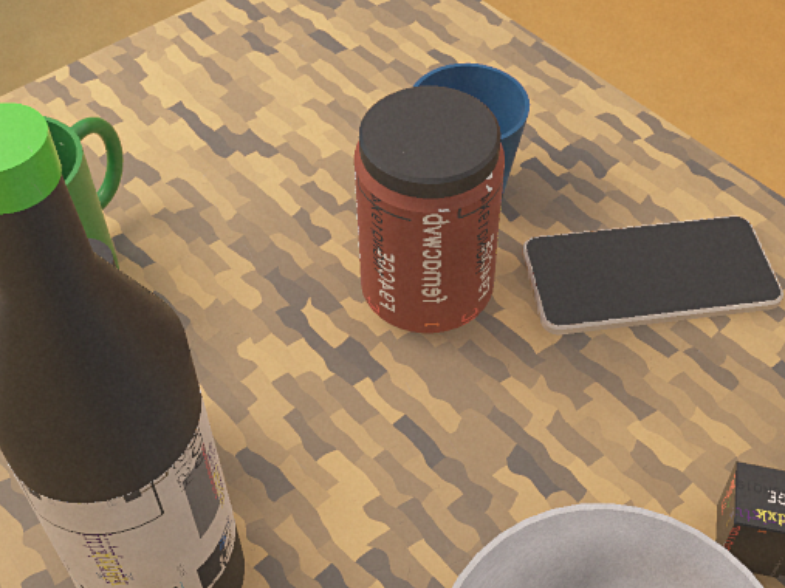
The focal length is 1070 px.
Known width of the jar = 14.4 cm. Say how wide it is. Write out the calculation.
Physical size = 14.4 cm (given)
Answer: 14.4 cm
